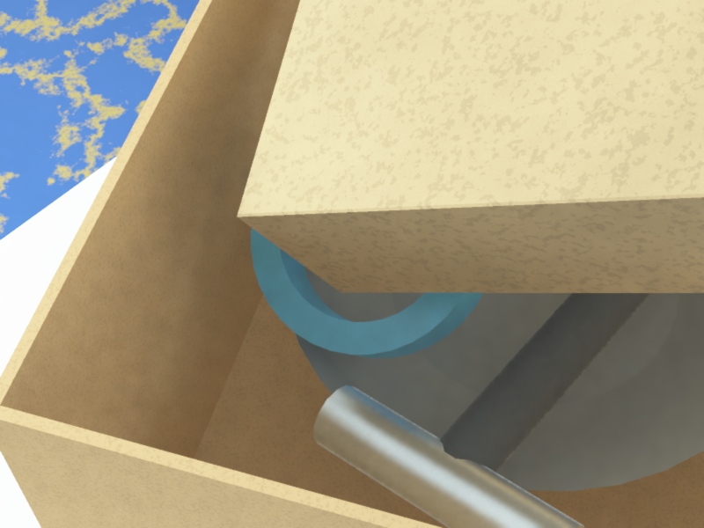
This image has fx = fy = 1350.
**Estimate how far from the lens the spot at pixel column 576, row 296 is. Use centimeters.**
Looks like 55.7 centimeters.

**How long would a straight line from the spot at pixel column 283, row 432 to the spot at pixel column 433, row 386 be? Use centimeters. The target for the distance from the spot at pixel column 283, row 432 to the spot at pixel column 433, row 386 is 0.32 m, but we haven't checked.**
Around 11 centimeters.

